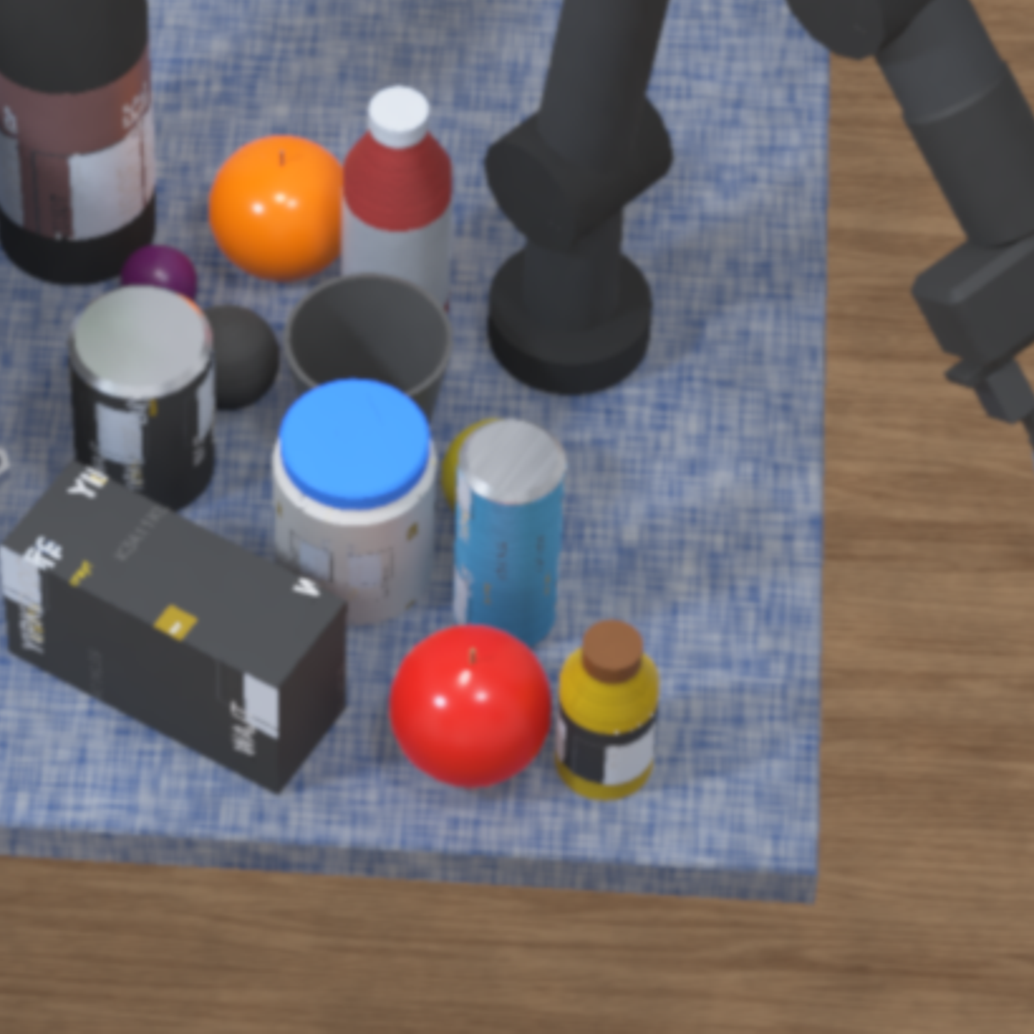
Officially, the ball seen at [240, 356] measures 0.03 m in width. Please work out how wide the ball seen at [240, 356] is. 0.03 m
